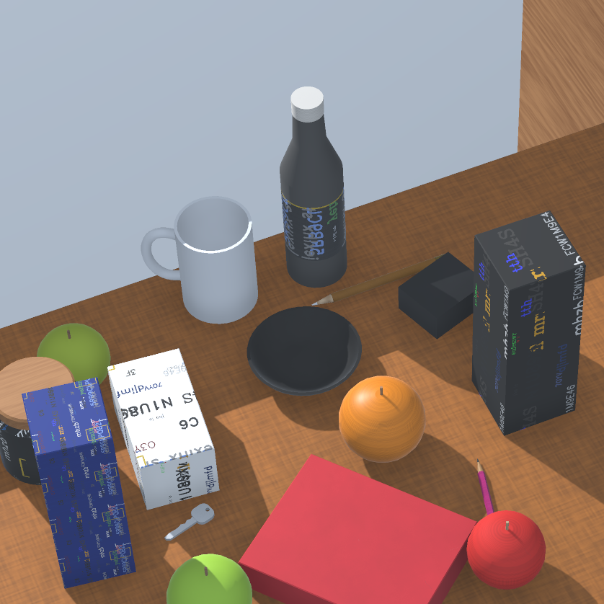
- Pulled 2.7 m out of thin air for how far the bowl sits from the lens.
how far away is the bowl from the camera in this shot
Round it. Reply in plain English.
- The bowl is at a depth of 2.2 m.
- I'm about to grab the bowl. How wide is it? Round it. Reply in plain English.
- For the bowl, the width is 0.1 m.
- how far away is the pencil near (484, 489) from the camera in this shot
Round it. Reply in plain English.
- The distance from the camera to the pencil near (484, 489) is 2.1 m.
